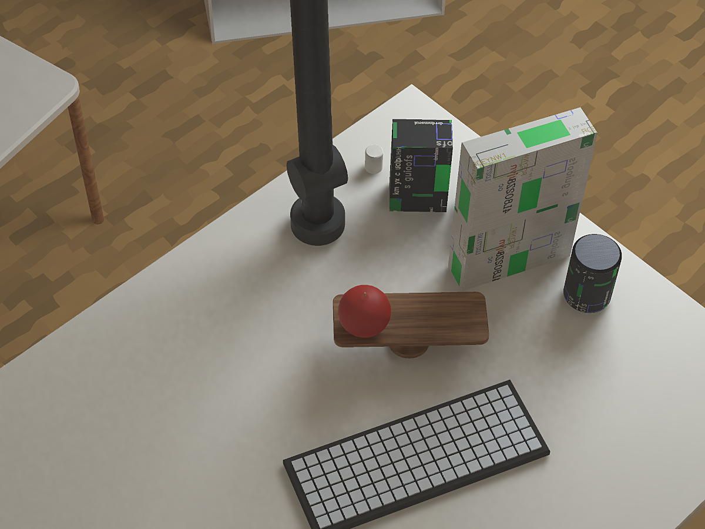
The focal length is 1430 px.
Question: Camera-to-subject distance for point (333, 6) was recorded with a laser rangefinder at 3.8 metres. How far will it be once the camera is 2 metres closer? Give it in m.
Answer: 1.8 metres

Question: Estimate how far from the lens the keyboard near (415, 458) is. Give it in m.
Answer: 2 metres

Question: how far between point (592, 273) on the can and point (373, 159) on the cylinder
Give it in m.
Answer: 0.42 metres

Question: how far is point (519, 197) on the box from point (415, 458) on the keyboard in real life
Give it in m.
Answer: 0.4 metres

